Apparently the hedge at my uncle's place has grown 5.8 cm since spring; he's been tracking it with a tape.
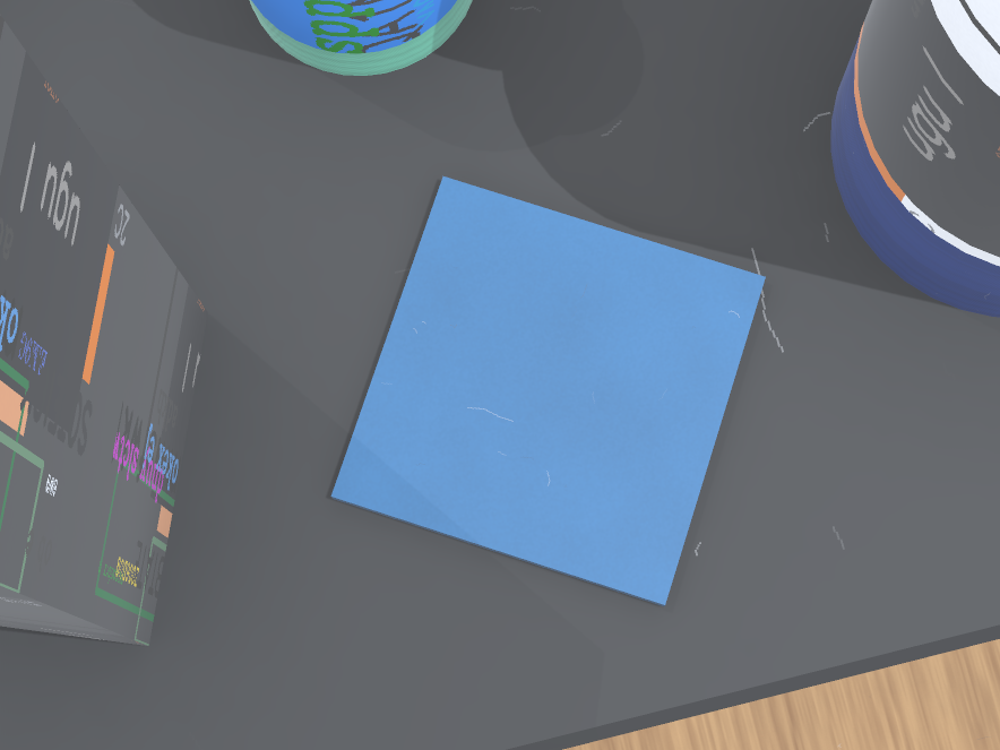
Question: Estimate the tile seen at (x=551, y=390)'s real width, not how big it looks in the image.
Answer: about 7.1 cm

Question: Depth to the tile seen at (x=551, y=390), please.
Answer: about 46.4 cm

